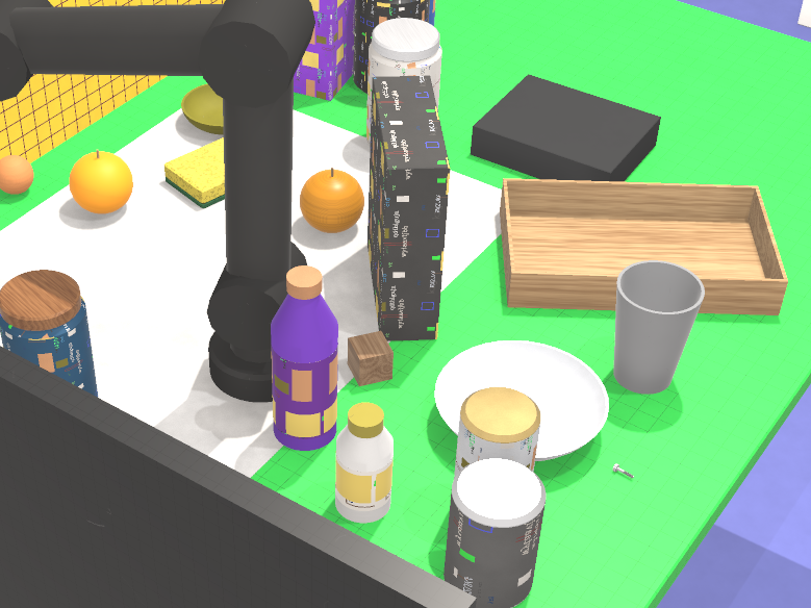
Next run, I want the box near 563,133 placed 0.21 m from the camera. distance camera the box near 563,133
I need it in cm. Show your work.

Real size ~ 18.3 cm
Edge pixels: (488, 111), (641, 161)
Size in pixels = sqrt((641 - 488)**2 + (161 - 111)**2) = 161 px
Focal length ~ 1450 px
Distance = focal length * real size / size in pixels = 1450 * 18.3 / 161 = 164.8 cm
